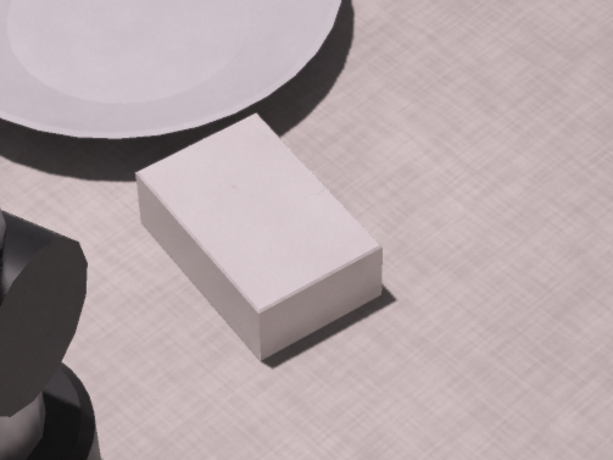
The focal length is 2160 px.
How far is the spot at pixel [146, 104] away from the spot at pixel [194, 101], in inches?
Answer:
I get 0.7 inches.
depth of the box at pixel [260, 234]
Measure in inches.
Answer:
The camera is 29.3 inches from the box at pixel [260, 234].
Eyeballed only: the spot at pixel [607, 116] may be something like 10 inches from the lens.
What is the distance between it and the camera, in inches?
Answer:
About 32.2 inches.
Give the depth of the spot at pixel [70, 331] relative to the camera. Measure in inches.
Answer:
Roughly 25.4 inches.
